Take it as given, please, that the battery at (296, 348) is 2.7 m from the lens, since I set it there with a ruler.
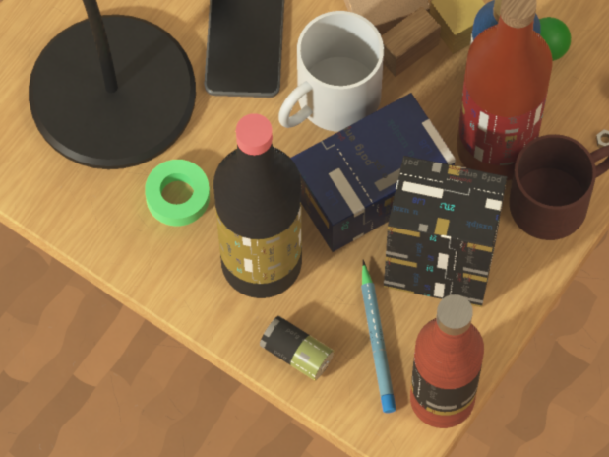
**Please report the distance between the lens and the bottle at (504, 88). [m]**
2.6 m

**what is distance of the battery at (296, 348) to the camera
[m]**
2.7 m

